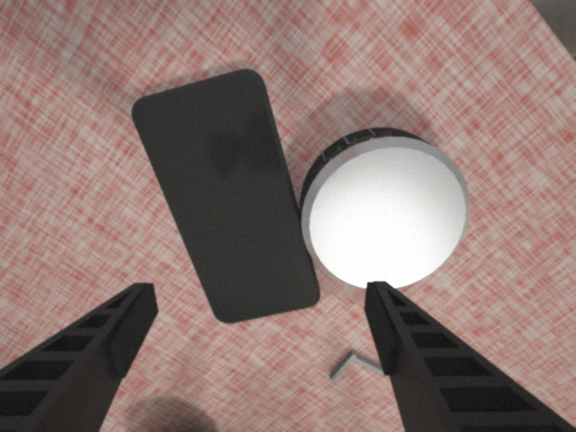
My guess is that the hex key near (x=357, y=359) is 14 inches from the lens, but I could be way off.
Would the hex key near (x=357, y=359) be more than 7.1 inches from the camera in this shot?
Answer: Yes.
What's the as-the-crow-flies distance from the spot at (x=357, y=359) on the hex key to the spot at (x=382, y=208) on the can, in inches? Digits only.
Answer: 5.1
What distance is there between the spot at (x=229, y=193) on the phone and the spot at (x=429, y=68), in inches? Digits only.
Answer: 4.9
